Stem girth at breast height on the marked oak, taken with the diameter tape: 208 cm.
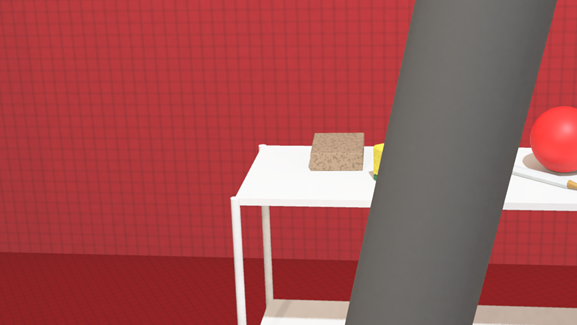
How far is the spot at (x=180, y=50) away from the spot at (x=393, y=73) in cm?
About 63 cm
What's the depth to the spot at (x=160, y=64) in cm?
About 312 cm
